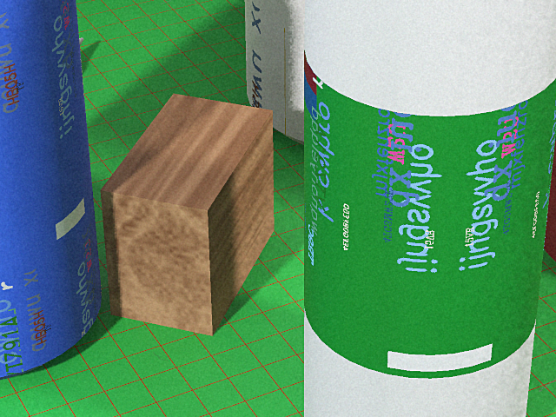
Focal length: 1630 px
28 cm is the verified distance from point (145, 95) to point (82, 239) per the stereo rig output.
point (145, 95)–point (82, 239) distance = 28 cm.
